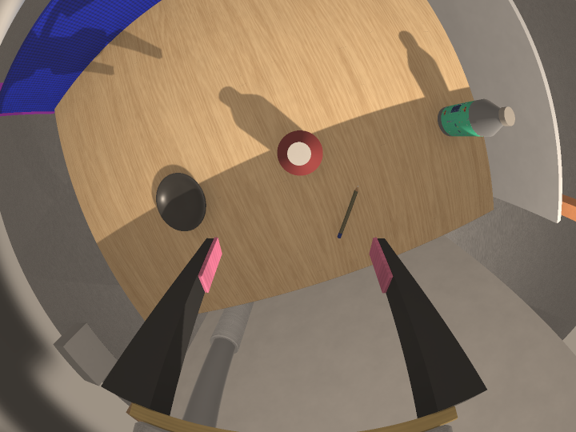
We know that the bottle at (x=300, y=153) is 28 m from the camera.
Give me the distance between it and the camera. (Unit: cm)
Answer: I think there's been a mix-up: it looks like 27.7 cm, not 28 m.
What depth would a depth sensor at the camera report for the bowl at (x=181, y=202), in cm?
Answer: It's roughly 46.5 cm from the lens.
